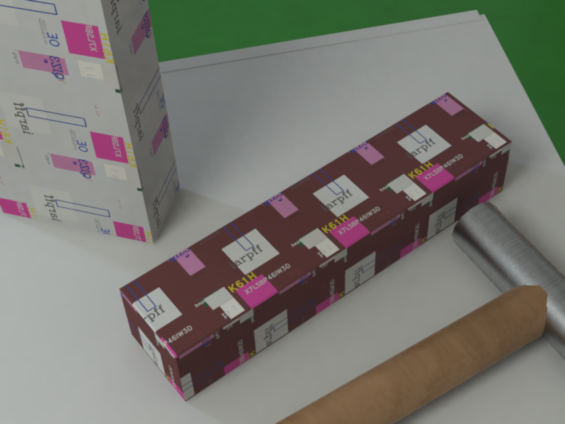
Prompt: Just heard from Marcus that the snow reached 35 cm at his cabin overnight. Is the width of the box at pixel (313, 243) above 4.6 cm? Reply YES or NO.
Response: YES.

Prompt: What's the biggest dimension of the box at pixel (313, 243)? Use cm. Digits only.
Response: 20.3

